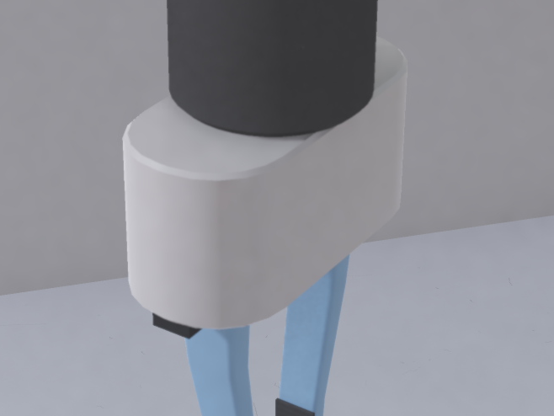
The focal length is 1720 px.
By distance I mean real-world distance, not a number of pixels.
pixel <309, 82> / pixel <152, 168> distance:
6 centimetres
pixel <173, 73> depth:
58 centimetres
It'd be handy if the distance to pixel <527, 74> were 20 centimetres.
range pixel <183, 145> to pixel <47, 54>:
54 centimetres
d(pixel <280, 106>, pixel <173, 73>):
4 centimetres
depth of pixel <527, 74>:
119 centimetres
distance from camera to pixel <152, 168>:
55 centimetres
